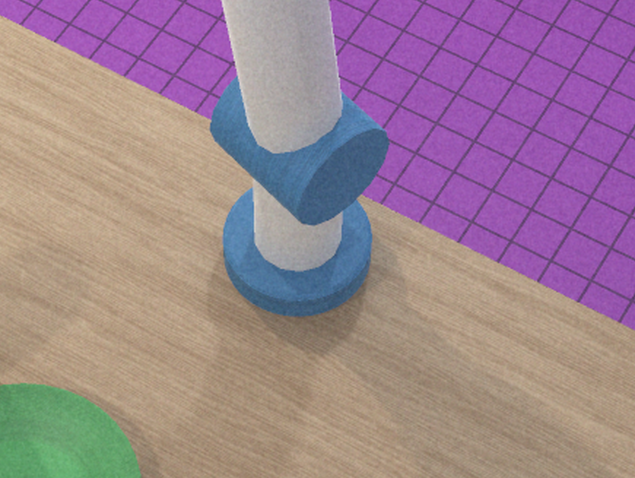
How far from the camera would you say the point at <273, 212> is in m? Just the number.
1.67

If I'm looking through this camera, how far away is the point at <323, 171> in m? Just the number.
1.58

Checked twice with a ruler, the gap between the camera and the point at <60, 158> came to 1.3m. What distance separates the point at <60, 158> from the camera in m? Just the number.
1.3

